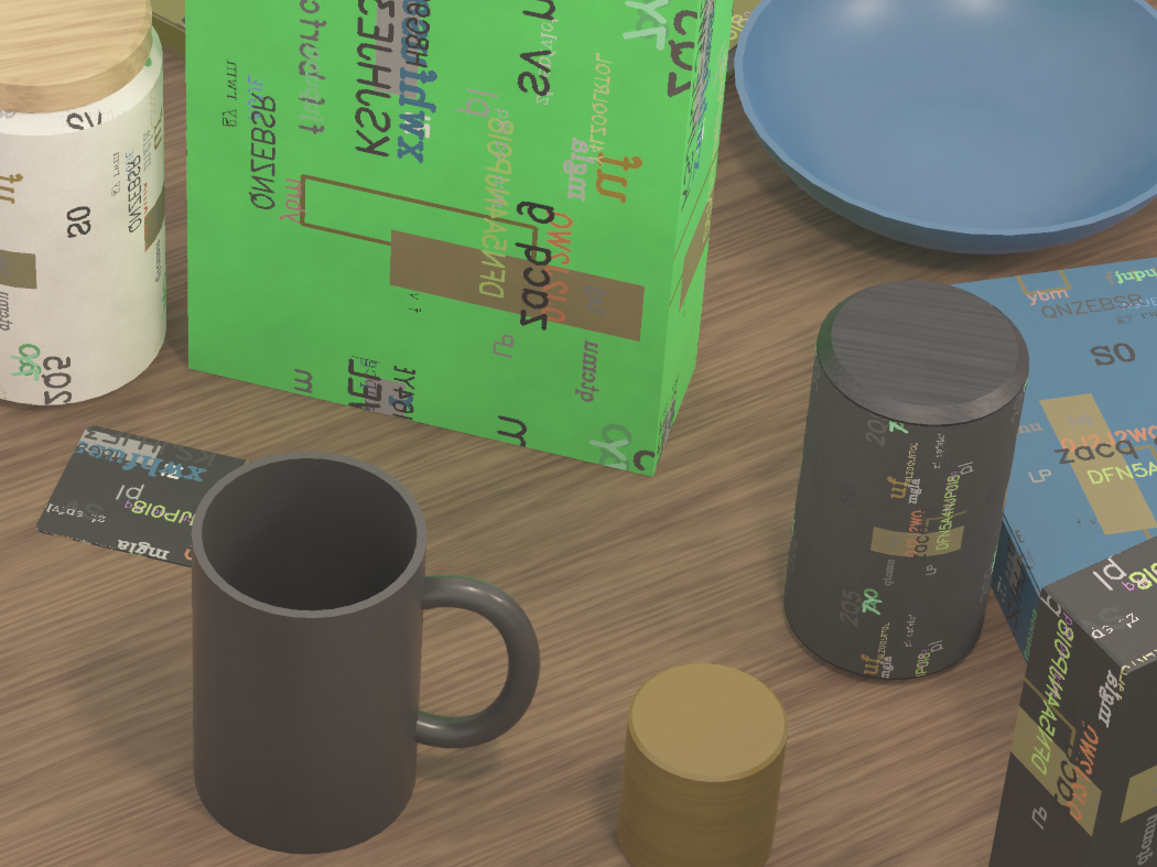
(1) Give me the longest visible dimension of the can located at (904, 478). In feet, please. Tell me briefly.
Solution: 0.4ft or so.
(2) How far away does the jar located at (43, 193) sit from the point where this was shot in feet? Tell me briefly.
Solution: About 4.5ft.
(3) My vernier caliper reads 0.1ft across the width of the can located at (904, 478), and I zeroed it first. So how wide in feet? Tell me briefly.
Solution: 0.1ft wide.
